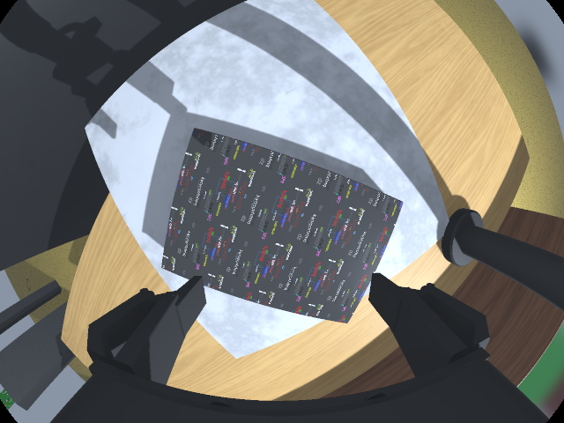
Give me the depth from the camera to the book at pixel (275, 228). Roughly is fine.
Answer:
Approximately 20 centimeters.
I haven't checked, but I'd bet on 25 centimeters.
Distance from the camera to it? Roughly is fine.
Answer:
Estimated at 20 centimeters.
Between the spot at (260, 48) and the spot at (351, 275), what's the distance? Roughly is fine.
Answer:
About 29 centimeters apart.
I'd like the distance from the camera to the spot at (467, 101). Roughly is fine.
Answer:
Its depth is about 22 centimeters.
